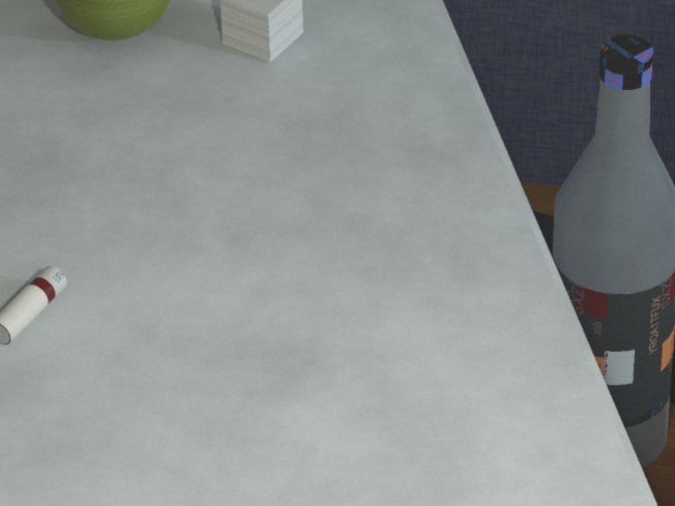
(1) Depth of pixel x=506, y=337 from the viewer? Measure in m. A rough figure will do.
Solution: It's roughly 1.5m from the lens.
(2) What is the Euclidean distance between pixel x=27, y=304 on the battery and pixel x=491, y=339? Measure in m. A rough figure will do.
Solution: About 0.2m, straight-line.
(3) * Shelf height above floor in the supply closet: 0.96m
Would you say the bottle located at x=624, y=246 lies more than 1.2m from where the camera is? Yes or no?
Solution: Yes
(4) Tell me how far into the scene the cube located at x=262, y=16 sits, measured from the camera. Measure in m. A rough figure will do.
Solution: The camera is 1.7m from the cube located at x=262, y=16.
